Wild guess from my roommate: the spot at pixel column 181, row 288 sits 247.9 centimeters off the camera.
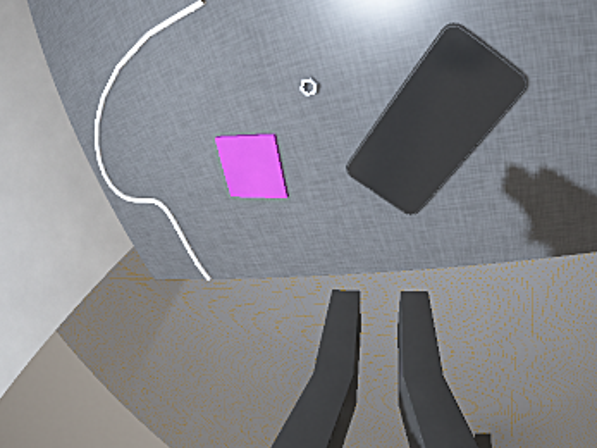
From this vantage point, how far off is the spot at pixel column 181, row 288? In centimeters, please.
~226.6 centimeters
